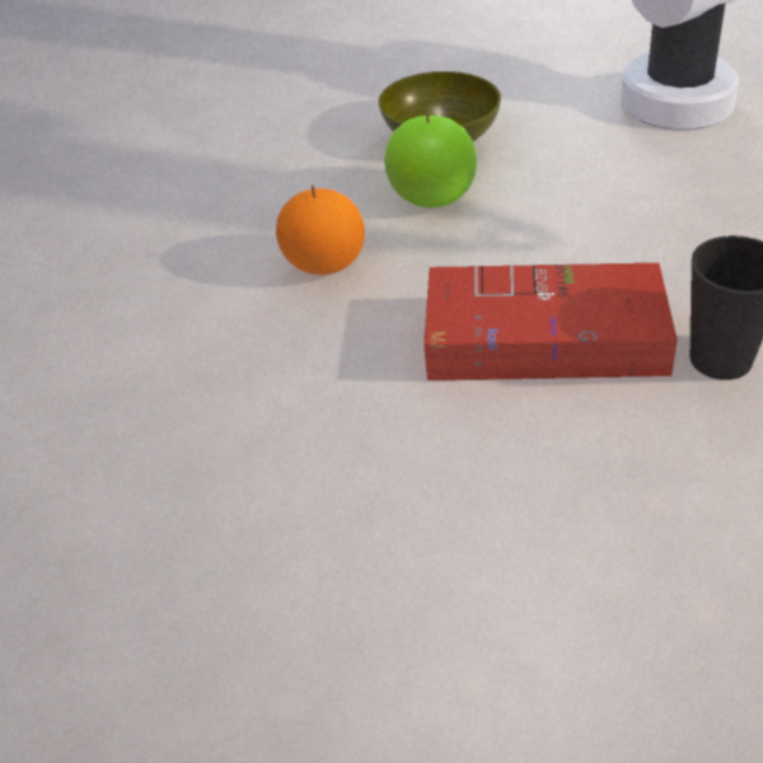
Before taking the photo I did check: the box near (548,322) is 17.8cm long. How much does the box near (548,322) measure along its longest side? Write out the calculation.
Physical span ≈ 17.8 cm (your figure)
Answer: 17.8 cm
